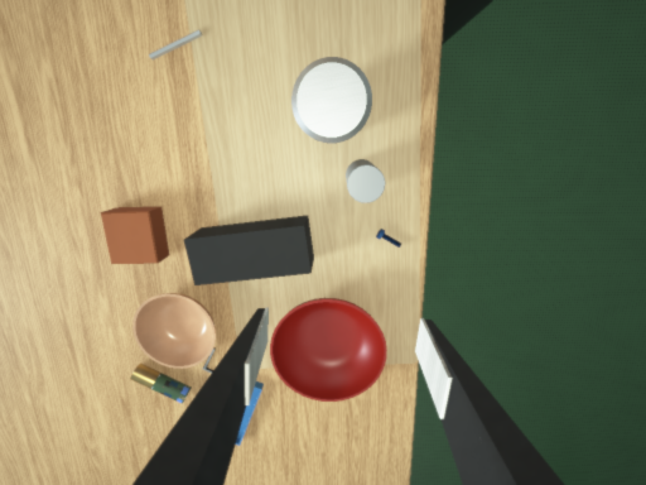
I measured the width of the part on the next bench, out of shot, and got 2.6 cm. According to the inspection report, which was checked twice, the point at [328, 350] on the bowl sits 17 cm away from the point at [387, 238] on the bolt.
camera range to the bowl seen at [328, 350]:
48 cm
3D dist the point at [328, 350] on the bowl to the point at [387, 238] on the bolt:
17 cm
